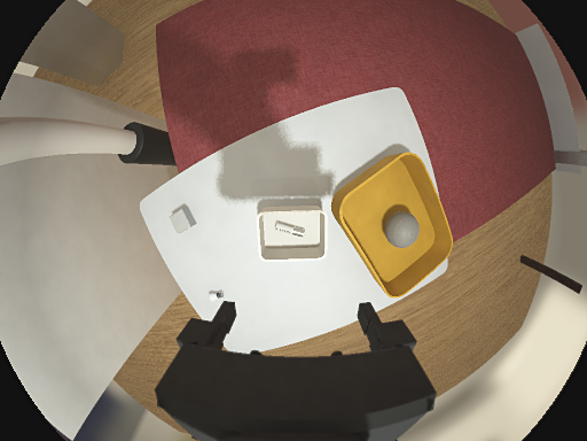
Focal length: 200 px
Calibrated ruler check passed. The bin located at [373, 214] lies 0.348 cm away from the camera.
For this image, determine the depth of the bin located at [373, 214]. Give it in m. About 0.348 metres, going by the photo. Is 0.348 cm a typo?
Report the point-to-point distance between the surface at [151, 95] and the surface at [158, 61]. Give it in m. 1.145 metres
